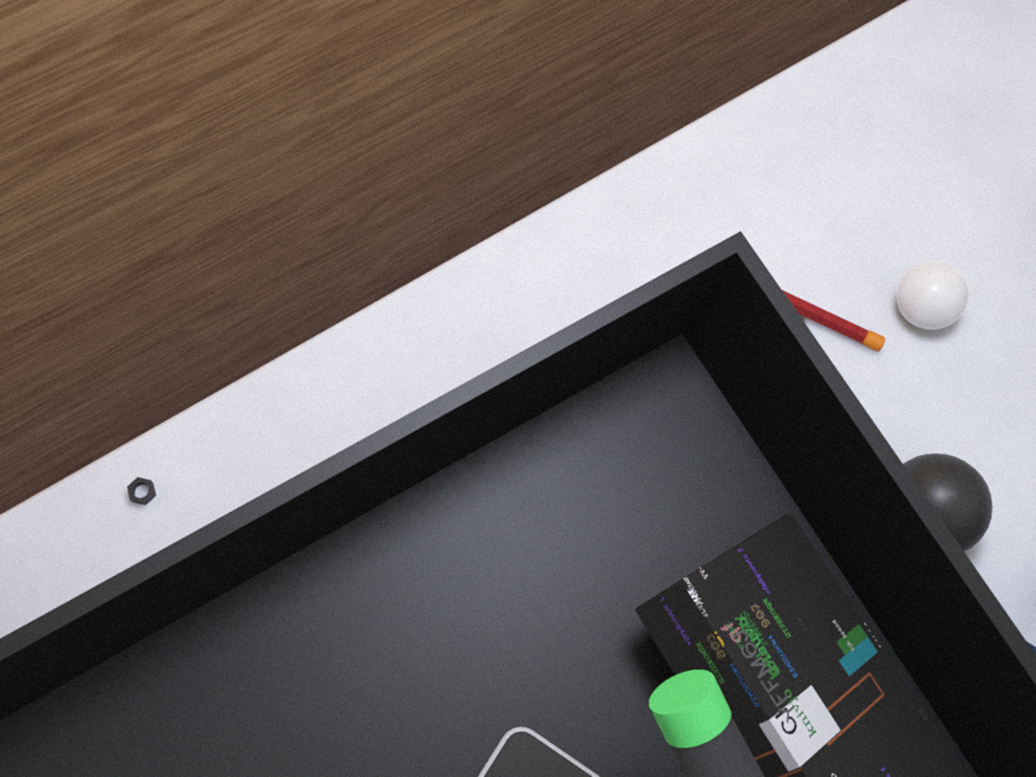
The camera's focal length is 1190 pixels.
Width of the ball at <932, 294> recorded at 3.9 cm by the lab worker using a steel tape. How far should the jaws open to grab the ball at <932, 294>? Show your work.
Actual span ≈ 3.9 cm (as stated)
So the width is 3.9 cm.
